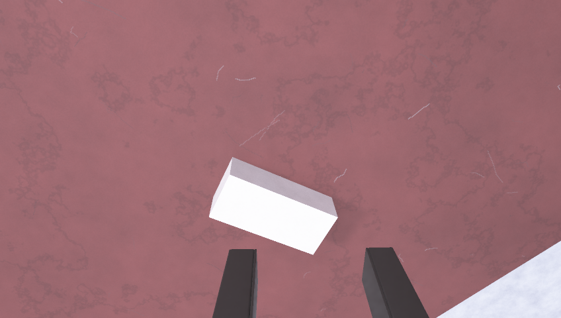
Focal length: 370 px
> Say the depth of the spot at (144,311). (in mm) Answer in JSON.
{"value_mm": 324}
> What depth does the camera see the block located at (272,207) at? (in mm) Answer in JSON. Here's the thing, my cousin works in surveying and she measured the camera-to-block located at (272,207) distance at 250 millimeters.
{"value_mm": 250}
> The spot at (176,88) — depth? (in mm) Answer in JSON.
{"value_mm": 237}
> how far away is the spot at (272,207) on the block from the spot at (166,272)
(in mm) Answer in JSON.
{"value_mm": 121}
